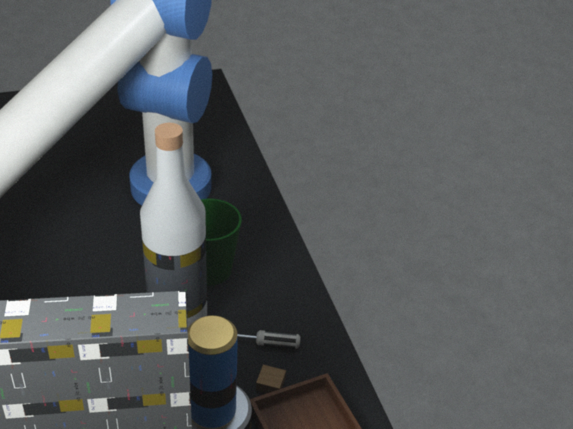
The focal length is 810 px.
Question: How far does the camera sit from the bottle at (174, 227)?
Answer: It's roughly 929 mm from the lens.

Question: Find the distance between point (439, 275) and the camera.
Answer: The camera is 2314 mm from point (439, 275).

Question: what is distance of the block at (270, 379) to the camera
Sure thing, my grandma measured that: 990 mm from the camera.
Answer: It's 990 mm.

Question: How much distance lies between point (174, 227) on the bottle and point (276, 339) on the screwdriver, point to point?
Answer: It comes to 213 mm.

